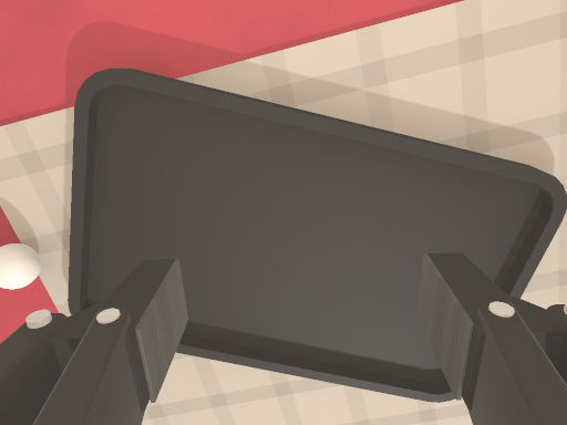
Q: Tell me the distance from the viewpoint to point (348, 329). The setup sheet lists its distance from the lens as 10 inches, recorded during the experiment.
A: 10 inches.
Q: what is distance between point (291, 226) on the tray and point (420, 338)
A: About 4.6 inches.
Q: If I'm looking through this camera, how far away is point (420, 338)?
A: About 10.1 inches.
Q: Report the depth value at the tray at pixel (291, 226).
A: About 9 inches.
